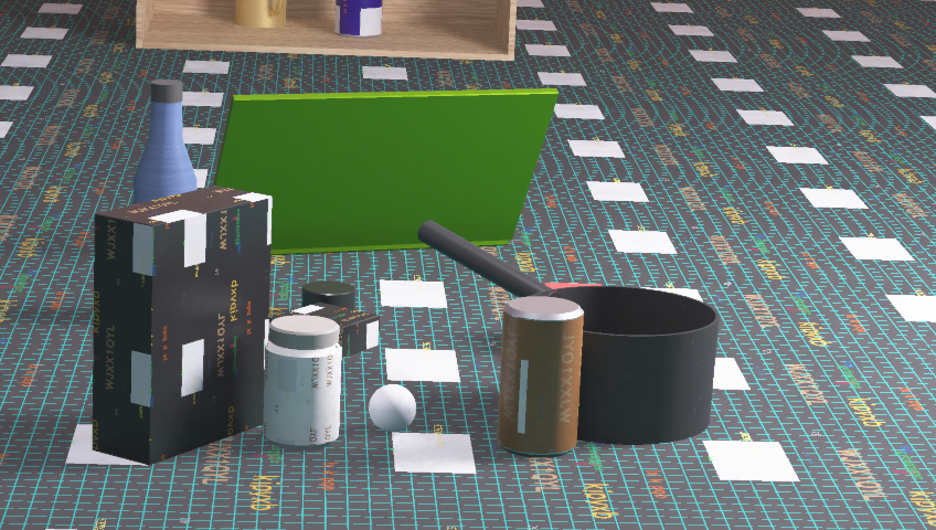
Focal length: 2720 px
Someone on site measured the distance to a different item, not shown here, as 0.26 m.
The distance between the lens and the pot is 2.26 m.
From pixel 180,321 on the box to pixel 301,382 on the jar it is 0.11 m.
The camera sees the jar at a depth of 2.2 m.
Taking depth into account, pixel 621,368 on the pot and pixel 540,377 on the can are 0.08 m apart.
